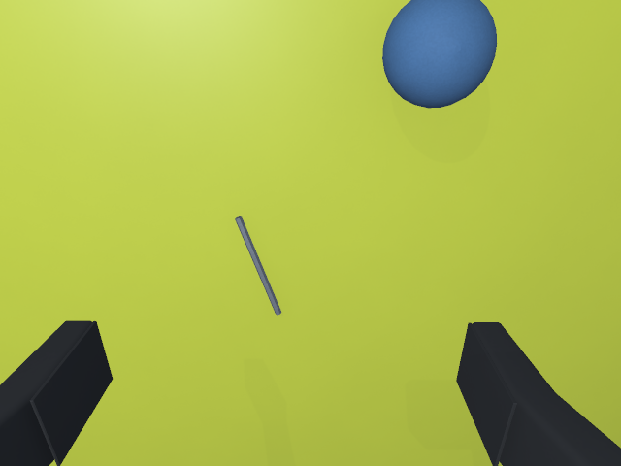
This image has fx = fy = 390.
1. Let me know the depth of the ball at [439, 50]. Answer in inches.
The ball at [439, 50] sits about 5 in away.
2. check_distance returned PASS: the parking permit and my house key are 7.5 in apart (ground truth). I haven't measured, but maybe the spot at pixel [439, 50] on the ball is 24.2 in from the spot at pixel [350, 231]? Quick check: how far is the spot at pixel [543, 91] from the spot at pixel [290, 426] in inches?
8.8 in or so.
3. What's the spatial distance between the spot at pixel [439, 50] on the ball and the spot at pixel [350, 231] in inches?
I'd say 3.6 in.
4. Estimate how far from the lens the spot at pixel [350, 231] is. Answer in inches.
That's 7.6 in.
